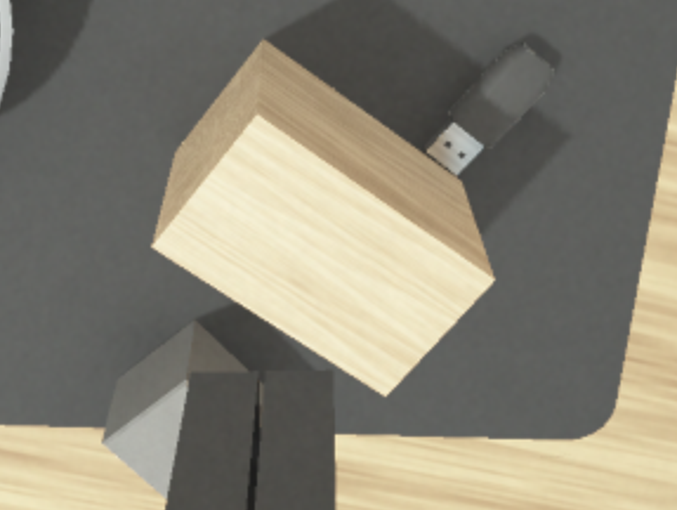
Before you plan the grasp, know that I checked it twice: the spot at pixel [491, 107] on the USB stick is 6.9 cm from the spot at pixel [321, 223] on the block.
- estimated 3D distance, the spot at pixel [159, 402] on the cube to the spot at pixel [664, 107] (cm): 16.5
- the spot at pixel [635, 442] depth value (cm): 36.6
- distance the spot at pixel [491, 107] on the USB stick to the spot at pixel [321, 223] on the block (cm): 6.9
